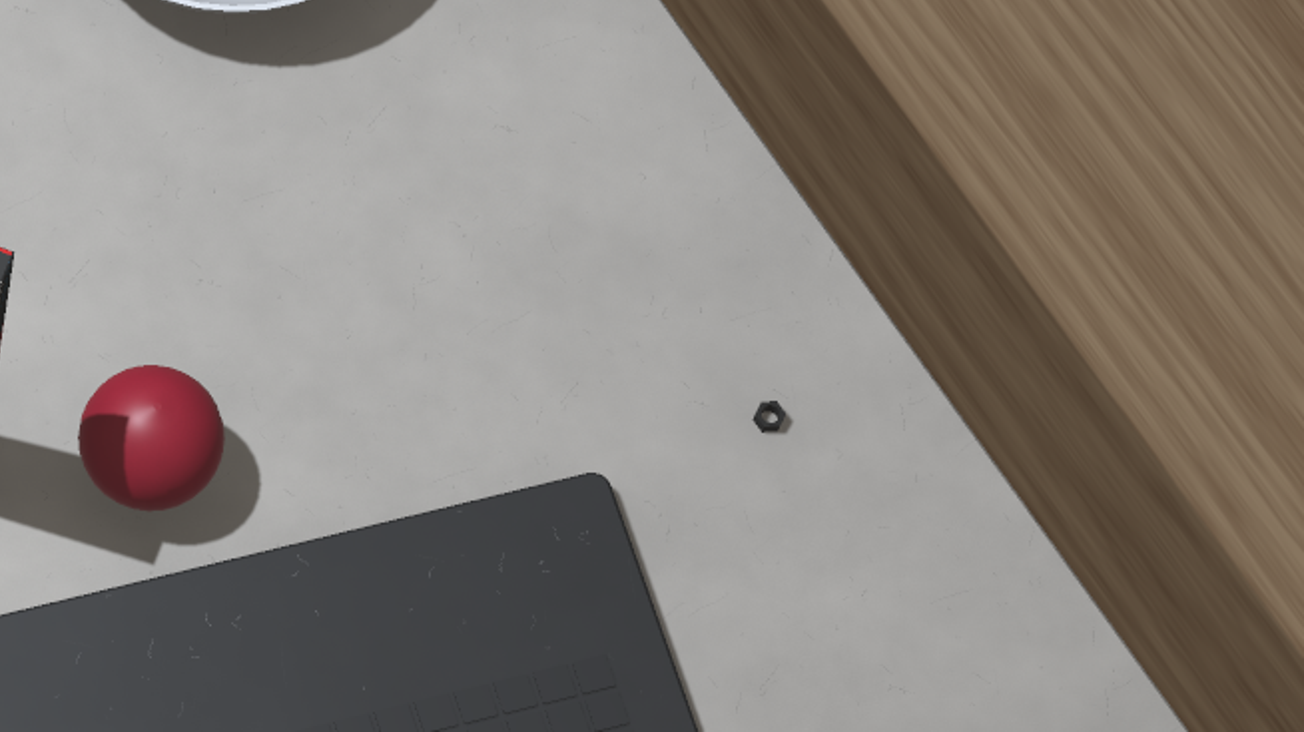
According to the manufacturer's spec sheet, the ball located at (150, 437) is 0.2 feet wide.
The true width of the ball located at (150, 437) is 0.2 feet.
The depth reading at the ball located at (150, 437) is 9.5 feet.
